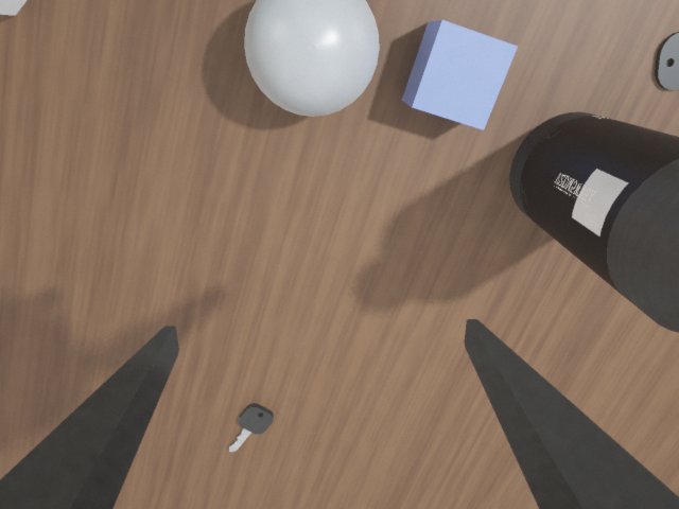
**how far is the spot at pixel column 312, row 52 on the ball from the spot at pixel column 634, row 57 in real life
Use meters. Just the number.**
0.169

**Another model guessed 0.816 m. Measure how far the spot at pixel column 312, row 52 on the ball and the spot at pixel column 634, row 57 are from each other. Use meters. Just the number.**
0.169

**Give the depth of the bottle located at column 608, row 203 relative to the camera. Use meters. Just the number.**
0.181

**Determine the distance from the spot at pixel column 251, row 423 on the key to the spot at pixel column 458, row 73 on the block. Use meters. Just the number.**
0.241

